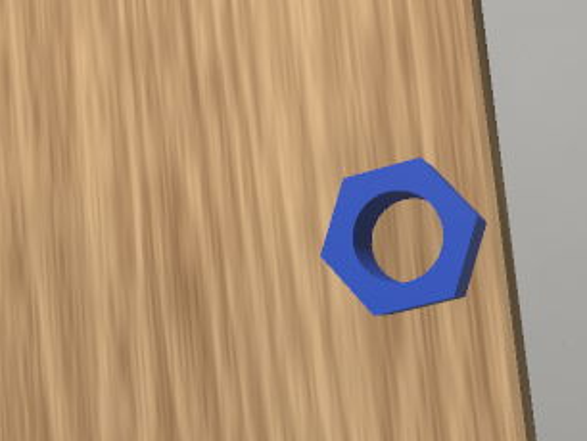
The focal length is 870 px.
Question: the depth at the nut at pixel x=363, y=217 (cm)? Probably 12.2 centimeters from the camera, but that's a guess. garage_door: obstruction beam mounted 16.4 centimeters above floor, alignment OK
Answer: About 20.2 centimeters.

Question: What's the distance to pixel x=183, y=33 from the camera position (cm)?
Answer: About 23.6 centimeters.

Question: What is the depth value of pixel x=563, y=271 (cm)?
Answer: About 105.8 centimeters.

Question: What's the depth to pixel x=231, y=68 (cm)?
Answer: About 23 centimeters.

